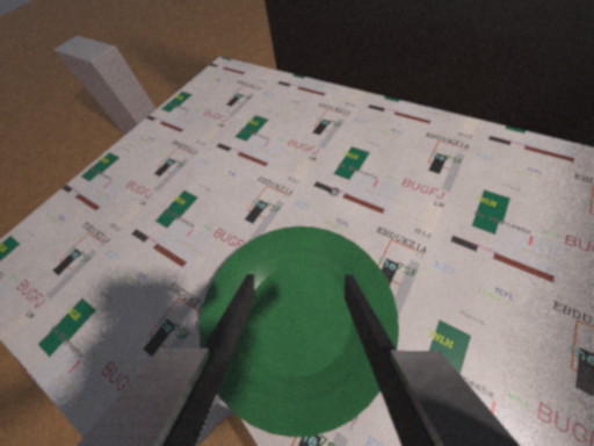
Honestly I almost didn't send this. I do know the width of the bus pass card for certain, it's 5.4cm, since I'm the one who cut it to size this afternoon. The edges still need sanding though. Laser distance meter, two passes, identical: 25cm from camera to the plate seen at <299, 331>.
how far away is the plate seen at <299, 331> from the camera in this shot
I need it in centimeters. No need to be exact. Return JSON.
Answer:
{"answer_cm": 25}
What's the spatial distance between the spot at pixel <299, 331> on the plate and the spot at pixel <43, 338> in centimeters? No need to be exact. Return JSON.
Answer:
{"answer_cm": 27}
